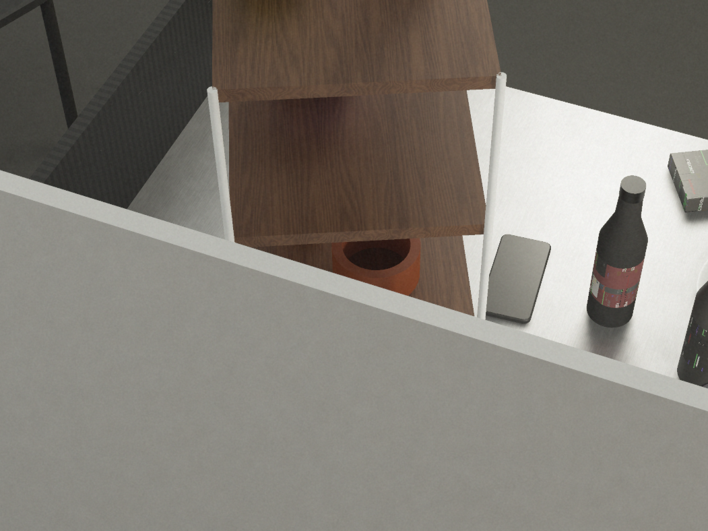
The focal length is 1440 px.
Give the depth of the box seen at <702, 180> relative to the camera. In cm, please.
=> 196
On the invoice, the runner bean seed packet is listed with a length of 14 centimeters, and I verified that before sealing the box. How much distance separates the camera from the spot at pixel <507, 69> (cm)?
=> 348
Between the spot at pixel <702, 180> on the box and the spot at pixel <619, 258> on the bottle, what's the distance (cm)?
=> 30
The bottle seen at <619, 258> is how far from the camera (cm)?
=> 173
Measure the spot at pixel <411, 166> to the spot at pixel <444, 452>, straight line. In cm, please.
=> 36
